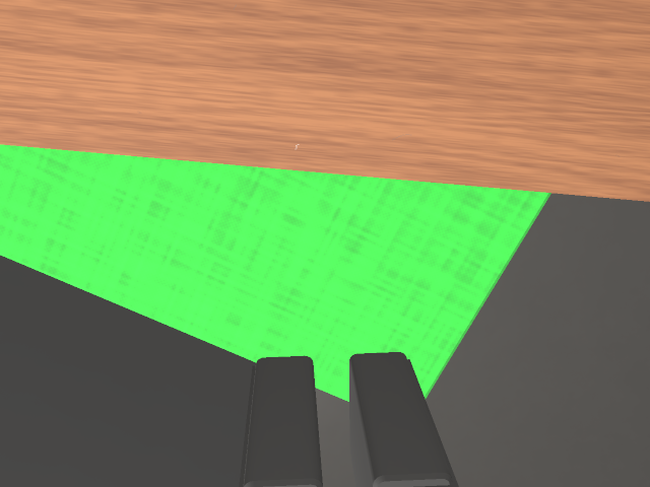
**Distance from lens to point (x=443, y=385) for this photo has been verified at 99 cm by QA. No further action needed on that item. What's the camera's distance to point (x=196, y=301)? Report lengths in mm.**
Depth: 183 mm.

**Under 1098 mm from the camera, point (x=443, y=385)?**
Yes.

